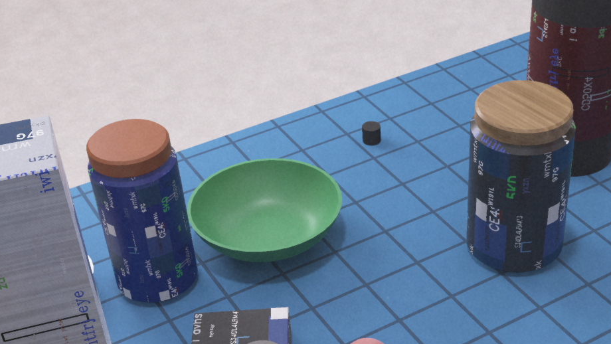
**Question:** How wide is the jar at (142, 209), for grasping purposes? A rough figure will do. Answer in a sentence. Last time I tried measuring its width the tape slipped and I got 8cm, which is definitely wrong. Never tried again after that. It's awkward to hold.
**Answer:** The true width of the jar at (142, 209) is 6cm.

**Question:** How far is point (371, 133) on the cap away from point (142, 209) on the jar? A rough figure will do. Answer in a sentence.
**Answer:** Going straight from point (371, 133) on the cap to point (142, 209) on the jar covers 29cm.

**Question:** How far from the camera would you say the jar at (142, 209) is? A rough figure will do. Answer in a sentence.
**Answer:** The z-distance from the camera to the jar at (142, 209) is 77cm.

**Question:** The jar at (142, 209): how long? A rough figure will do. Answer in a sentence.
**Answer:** The longest visible dimension of the jar at (142, 209) is 15cm.

